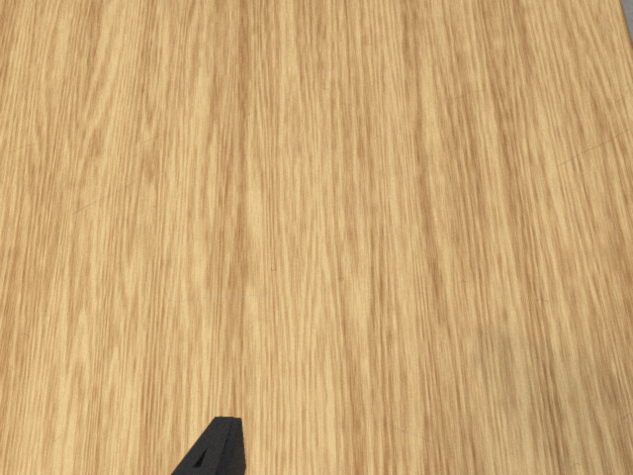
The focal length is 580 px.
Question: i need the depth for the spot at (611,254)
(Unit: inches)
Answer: 10 in

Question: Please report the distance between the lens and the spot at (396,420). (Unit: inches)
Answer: 9.7 in

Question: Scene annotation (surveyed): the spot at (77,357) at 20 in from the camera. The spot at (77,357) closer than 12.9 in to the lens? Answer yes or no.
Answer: no

